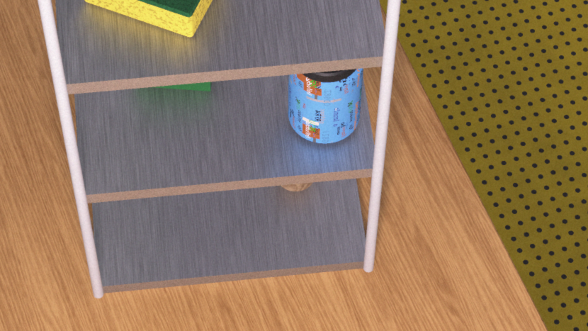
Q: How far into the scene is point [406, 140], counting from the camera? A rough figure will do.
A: The range from the camera to point [406, 140] is 2.1 metres.
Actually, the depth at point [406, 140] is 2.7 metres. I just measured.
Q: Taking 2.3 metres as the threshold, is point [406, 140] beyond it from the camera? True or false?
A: True.
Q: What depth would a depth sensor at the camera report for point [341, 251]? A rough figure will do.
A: The z-distance from the camera to point [341, 251] is 2.6 metres.
